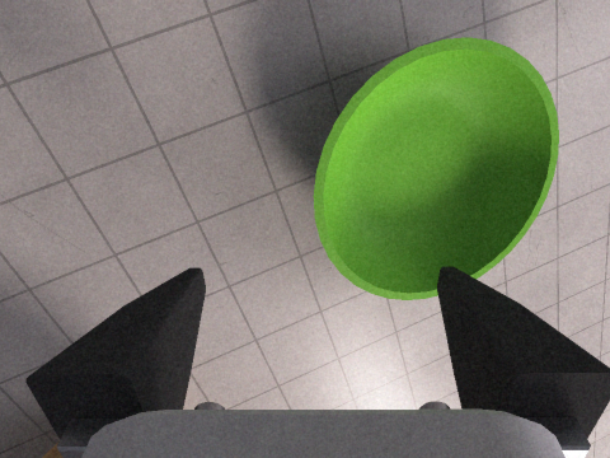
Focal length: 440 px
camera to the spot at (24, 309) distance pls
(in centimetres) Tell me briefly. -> About 14.1 centimetres from the camera.
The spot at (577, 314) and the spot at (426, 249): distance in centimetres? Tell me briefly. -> 11.5 centimetres or so.
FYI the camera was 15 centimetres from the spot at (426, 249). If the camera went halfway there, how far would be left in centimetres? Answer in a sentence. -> That would be 7.5 centimetres.
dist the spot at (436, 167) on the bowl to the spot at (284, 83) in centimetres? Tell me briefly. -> 5.7 centimetres
